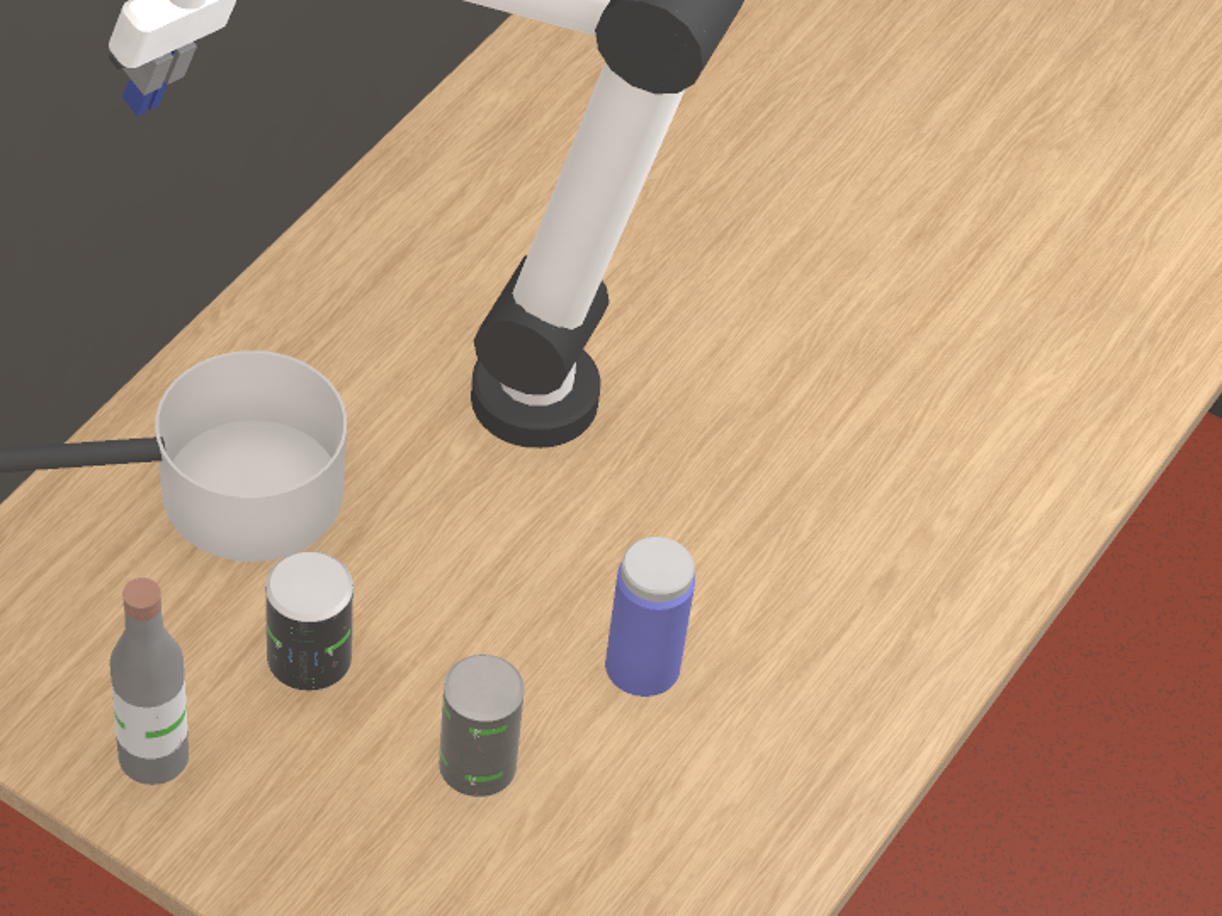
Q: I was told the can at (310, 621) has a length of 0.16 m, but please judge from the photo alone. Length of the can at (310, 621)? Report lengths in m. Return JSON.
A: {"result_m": 0.12}
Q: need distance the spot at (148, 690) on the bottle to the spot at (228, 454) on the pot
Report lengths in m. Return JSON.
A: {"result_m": 0.38}
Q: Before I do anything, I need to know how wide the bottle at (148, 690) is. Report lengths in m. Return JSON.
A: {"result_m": 0.06}
